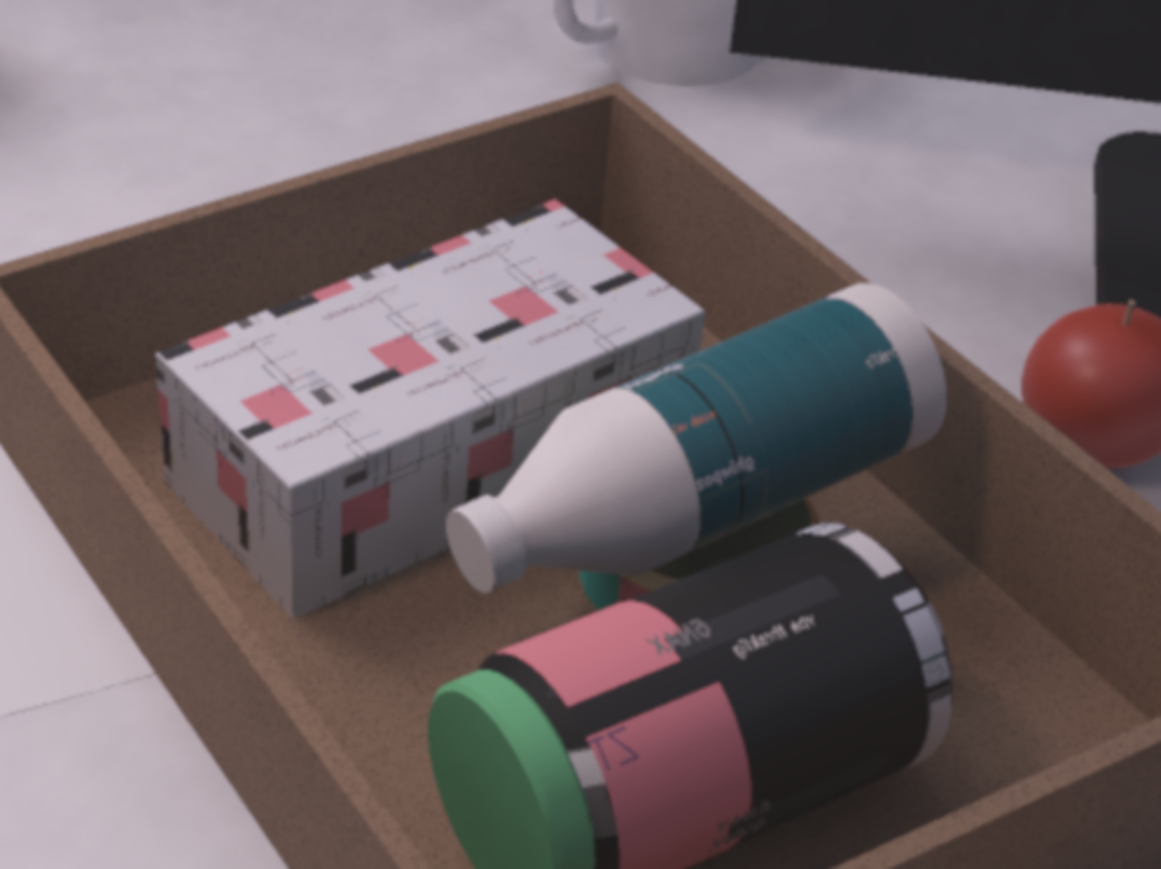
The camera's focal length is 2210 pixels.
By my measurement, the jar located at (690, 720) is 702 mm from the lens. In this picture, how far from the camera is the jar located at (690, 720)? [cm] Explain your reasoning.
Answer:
Distance = 70.2 cm (your figure)
No estimate is needed, so the answer is 70.2 cm.
